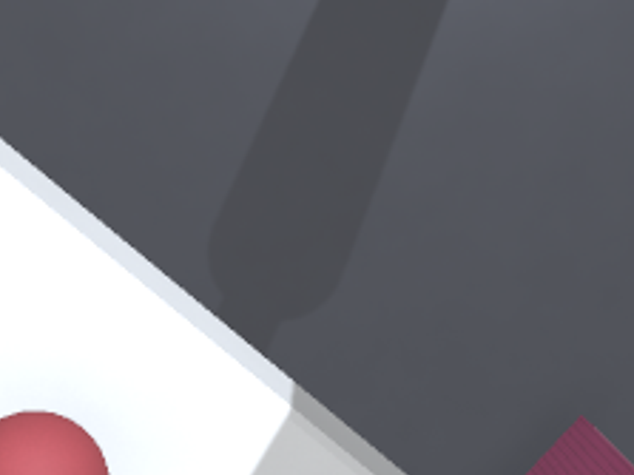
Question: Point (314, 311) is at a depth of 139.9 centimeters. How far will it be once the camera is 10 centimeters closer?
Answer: 129.9 centimeters

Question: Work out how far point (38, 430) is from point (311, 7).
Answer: approx. 113.8 centimeters

